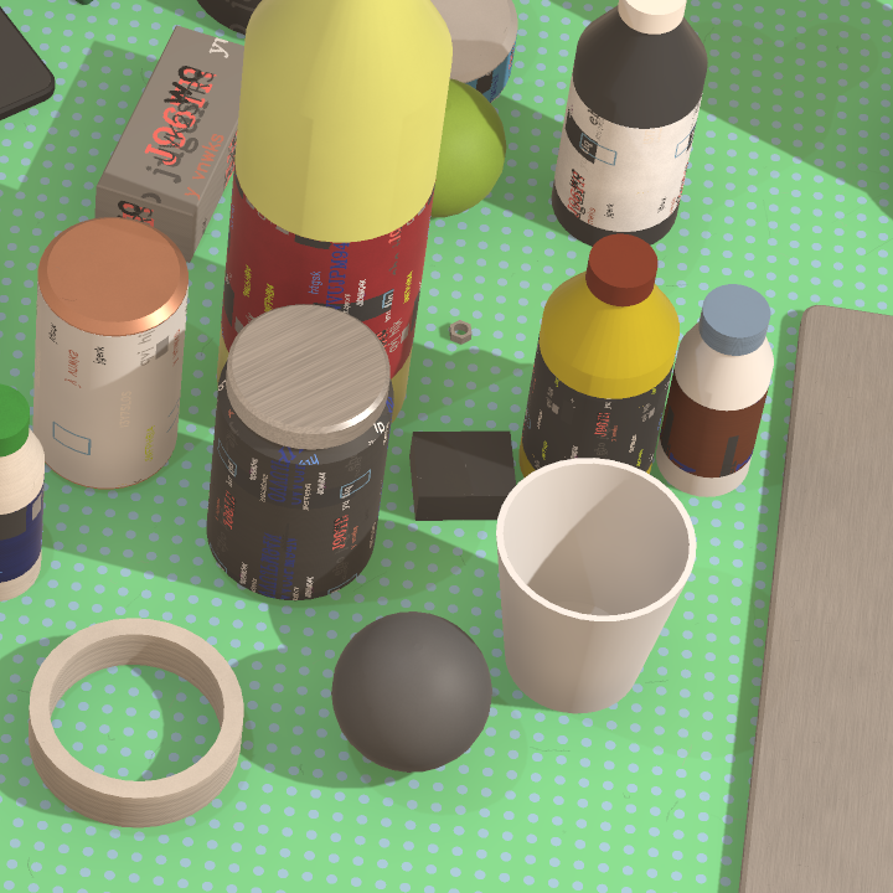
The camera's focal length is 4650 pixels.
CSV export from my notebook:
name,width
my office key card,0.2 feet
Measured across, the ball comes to 0.2 feet.
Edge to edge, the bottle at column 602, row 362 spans 0.2 feet.
